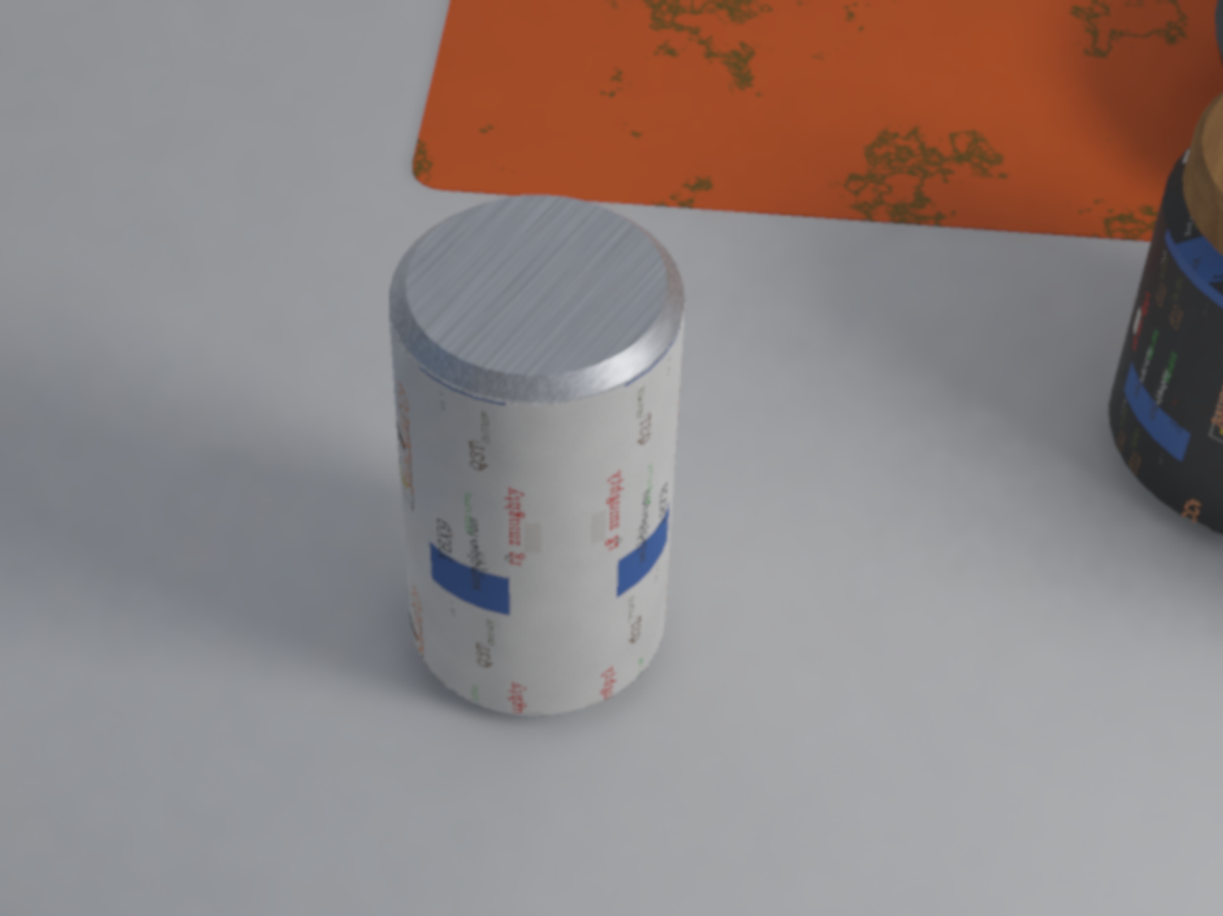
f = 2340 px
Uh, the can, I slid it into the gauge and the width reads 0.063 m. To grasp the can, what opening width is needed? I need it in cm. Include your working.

Physical size = 6.3 cm (as stated)
No estimate is needed, so the answer is 6.3 cm.
